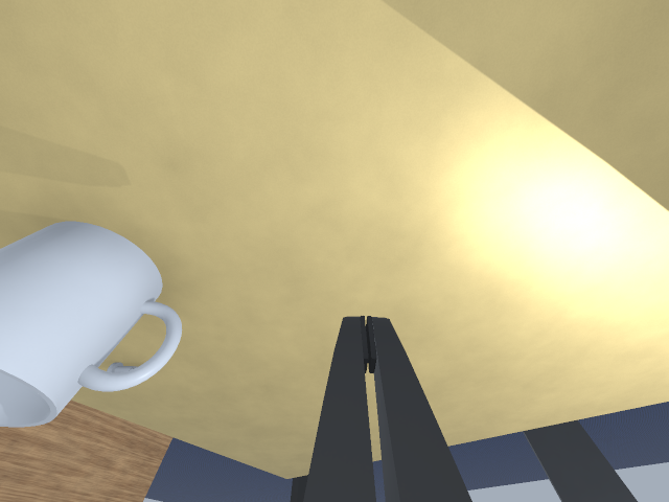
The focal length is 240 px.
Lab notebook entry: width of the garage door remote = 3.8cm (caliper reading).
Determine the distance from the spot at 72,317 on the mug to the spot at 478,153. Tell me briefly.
Going straight from the spot at 72,317 on the mug to the spot at 478,153 covers 25.3cm.
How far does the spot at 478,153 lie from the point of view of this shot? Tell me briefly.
Seen from the camera, the spot at 478,153 lies at a depth of 14.2cm.
